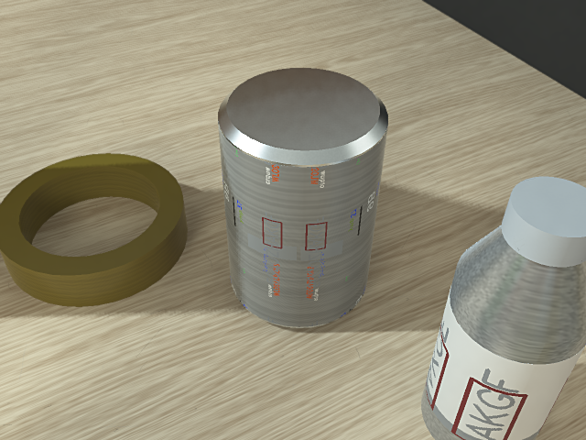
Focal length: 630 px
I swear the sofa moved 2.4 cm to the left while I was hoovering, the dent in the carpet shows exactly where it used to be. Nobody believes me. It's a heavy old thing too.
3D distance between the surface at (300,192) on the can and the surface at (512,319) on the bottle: 9.5 cm.
